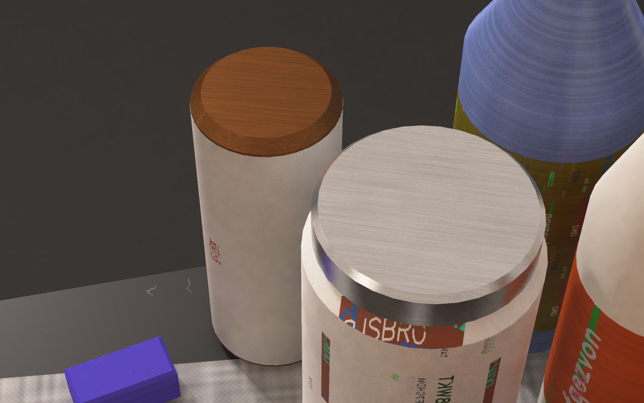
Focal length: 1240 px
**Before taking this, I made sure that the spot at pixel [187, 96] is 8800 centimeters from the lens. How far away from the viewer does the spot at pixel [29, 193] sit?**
138.7 centimeters.

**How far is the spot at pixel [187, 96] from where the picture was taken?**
I think there's been a mix-up: it looks like 149 centimeters, not 8800 centimeters.

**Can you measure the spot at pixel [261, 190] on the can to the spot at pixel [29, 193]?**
It's about 100.8 centimeters.

